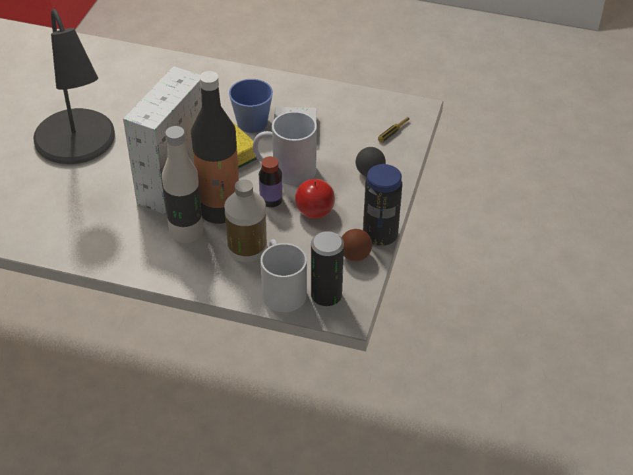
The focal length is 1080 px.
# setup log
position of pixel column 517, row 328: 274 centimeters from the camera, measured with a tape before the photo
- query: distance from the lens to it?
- That's 274 centimeters.
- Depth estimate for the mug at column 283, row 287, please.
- The camera is 175 centimeters from the mug at column 283, row 287.
